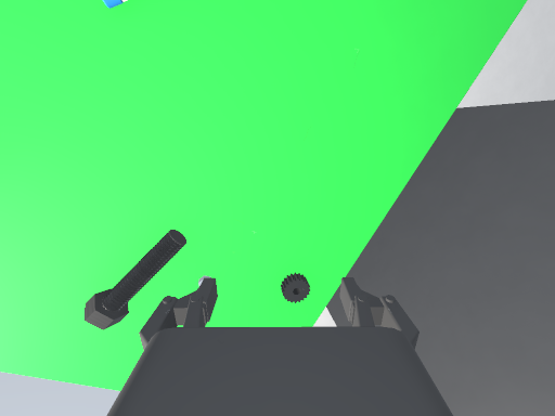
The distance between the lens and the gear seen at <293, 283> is 27cm.
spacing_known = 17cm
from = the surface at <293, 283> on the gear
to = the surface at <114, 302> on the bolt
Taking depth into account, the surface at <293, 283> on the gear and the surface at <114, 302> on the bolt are 17cm apart.
